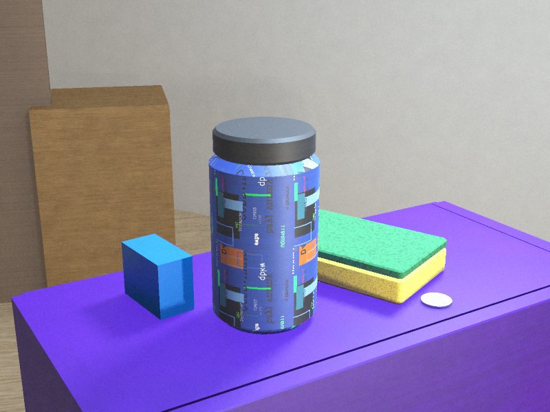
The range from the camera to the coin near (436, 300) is 485 mm.
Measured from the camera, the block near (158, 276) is 453 mm away.
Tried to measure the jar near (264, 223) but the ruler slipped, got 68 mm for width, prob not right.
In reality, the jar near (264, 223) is 62 mm wide.
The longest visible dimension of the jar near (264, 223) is 128 mm.
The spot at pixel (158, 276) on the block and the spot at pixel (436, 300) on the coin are 178 mm apart.
